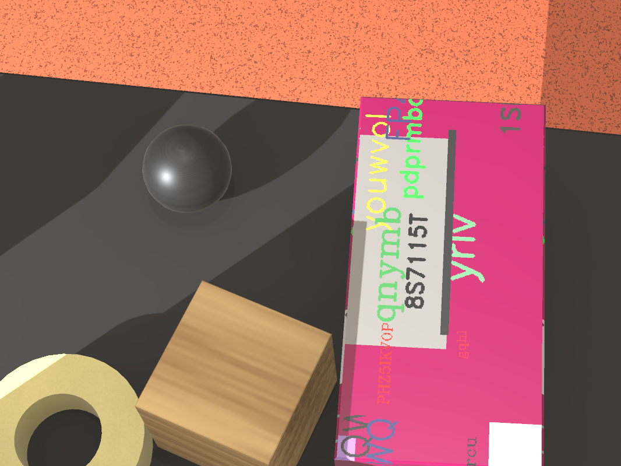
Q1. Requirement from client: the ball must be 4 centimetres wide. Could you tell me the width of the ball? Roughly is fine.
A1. 3 centimetres

